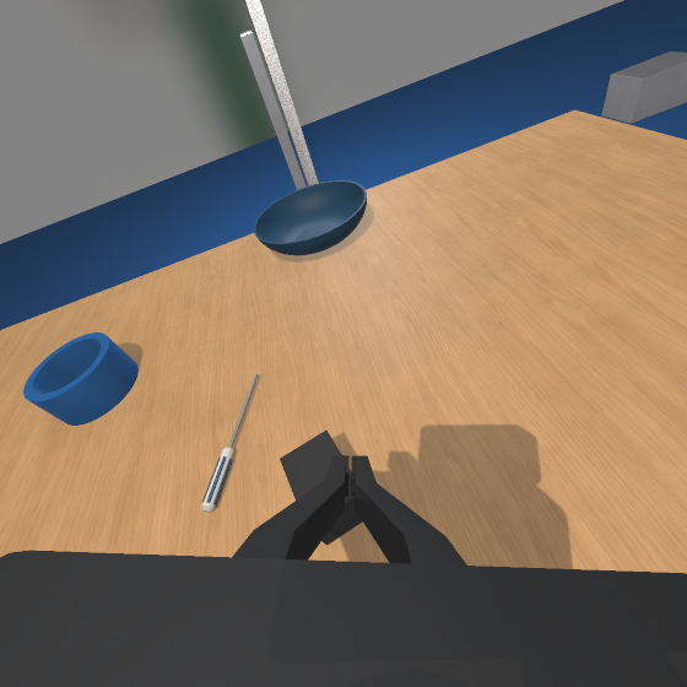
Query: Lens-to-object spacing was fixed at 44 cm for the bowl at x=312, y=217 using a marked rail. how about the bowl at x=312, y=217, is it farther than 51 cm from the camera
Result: nope
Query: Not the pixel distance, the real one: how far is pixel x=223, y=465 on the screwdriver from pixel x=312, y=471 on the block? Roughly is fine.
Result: approx. 8 cm
